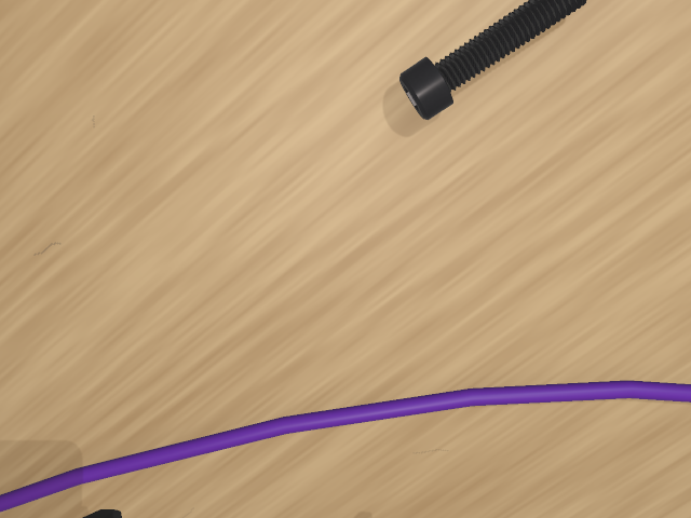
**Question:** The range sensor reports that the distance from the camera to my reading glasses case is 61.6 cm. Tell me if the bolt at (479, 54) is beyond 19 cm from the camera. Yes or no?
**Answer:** No.

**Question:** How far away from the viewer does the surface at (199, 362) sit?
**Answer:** 19 cm.

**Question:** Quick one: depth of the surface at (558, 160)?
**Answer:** 17 cm.

